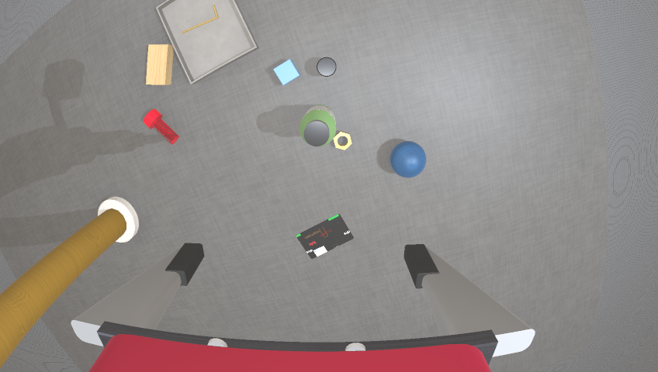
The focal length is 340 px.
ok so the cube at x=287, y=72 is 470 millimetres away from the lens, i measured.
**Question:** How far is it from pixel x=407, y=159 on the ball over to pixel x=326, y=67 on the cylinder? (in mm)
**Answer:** About 176 millimetres.

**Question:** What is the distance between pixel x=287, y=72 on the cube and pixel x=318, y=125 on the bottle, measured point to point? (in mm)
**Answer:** About 133 millimetres.

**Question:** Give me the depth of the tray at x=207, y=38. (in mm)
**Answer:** About 475 millimetres.

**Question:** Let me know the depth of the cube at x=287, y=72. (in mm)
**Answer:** 470 millimetres.

